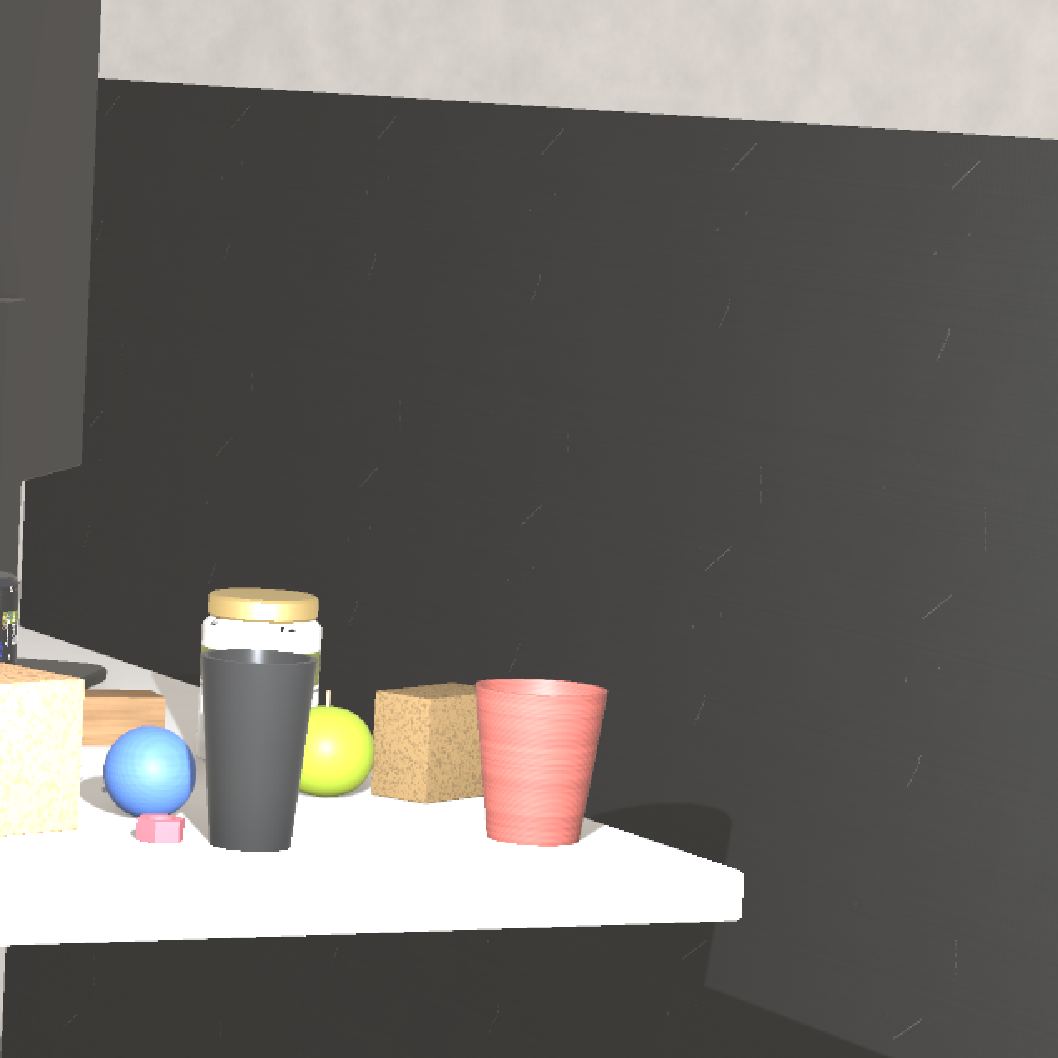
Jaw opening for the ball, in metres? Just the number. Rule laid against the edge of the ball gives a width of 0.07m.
0.07

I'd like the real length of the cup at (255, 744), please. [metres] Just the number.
0.16

